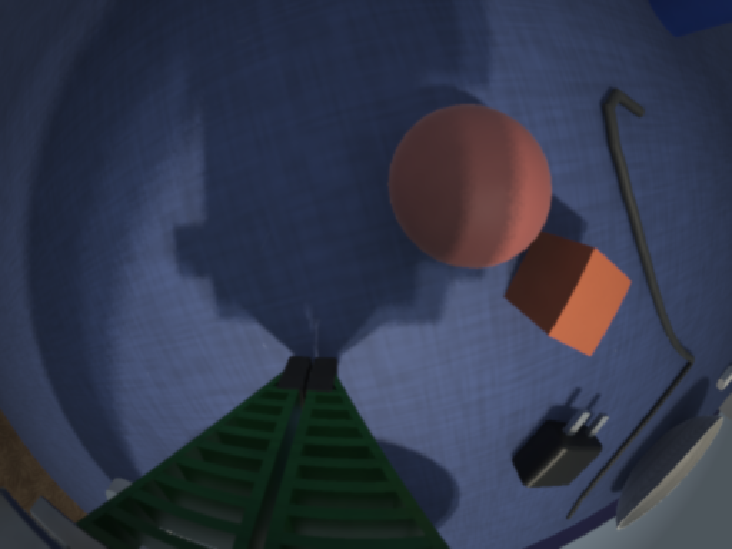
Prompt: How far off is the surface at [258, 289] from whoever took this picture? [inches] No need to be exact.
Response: 4 inches

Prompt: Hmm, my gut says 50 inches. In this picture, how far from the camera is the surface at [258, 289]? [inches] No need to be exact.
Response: 4 inches

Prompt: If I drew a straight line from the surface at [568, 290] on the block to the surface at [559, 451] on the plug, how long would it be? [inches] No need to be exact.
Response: 4 inches

